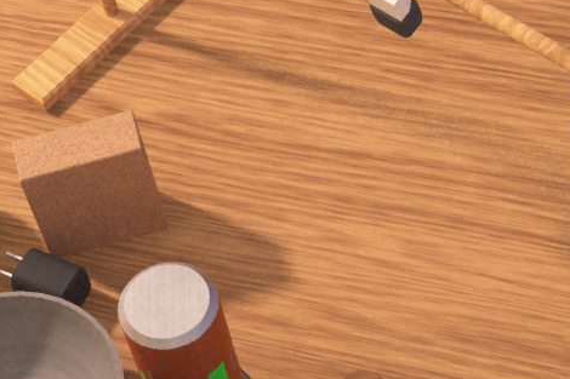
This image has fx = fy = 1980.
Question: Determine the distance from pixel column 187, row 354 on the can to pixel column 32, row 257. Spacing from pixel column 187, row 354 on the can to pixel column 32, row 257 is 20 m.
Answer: Roughly 20 centimeters. The 20 m figure must have the wrong number or unit.

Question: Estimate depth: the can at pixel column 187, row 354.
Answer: 102 centimeters

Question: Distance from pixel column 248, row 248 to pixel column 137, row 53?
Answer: 17 centimeters

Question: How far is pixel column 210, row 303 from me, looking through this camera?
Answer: 102 centimeters

